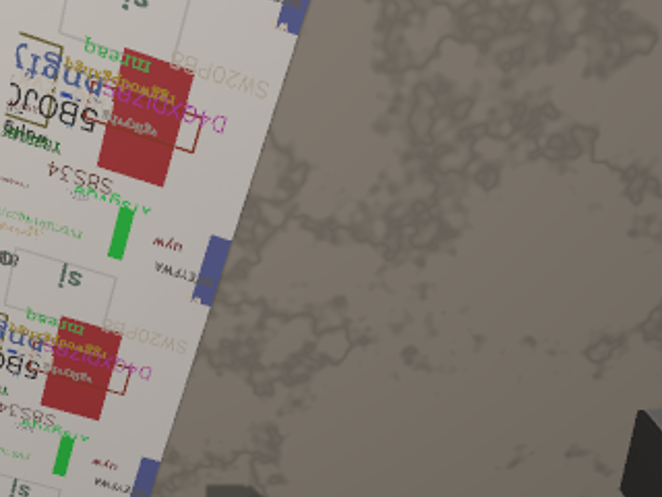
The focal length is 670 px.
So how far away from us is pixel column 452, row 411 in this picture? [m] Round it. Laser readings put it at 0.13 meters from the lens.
0.13 meters
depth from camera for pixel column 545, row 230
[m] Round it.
0.12 meters
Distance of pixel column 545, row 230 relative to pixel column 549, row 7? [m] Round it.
0.04 meters
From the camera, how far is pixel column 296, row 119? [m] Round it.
0.11 meters
